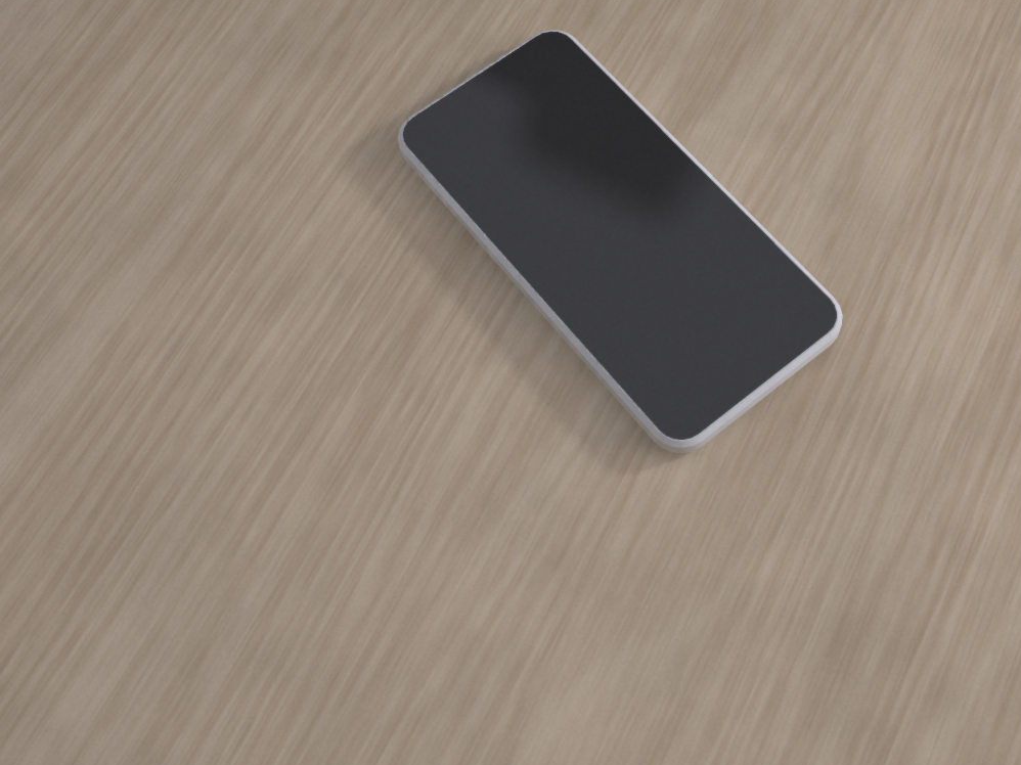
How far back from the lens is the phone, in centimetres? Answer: 45.4 centimetres
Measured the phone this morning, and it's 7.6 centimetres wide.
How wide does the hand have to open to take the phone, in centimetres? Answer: 7.6 centimetres
